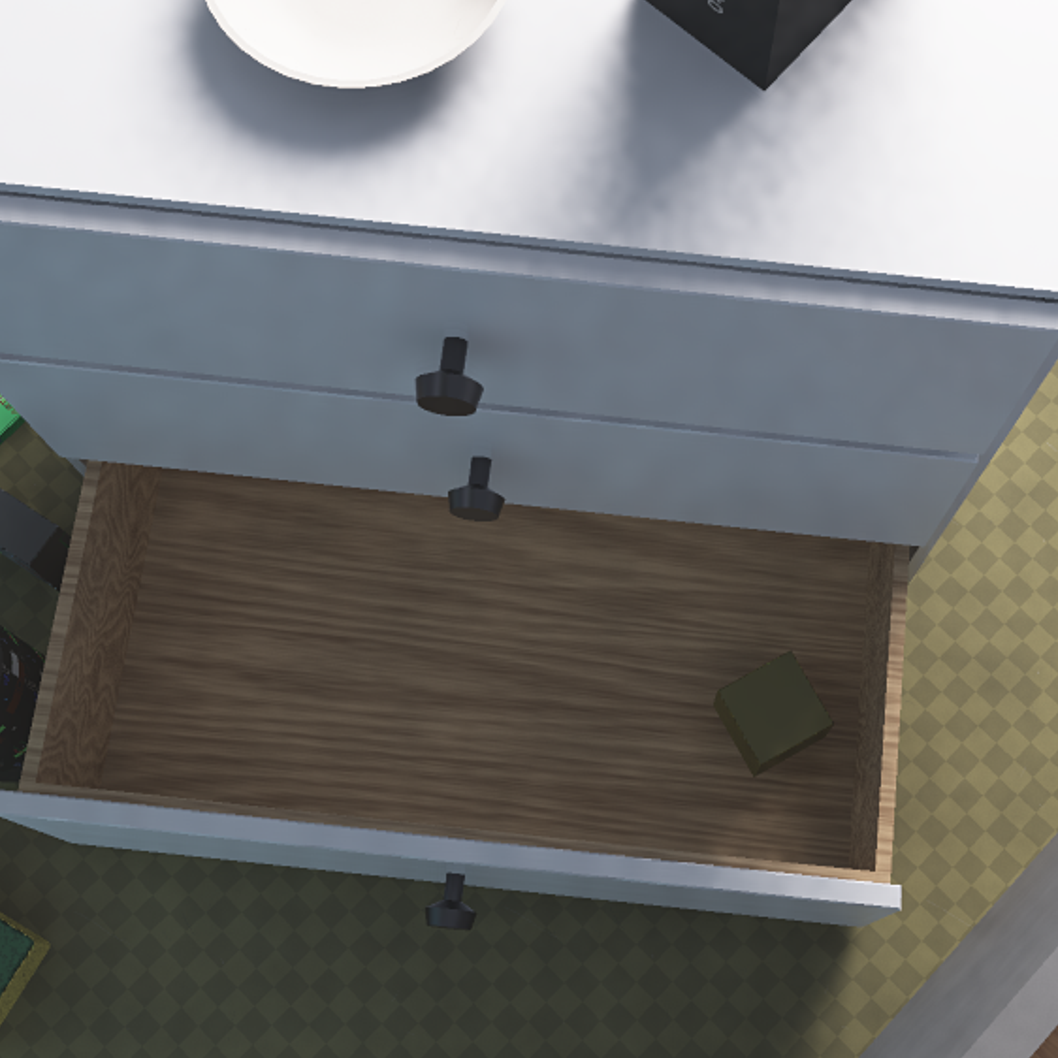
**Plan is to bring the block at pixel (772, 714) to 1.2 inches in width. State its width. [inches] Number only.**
2.2

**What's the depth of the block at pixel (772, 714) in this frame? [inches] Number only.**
40.5

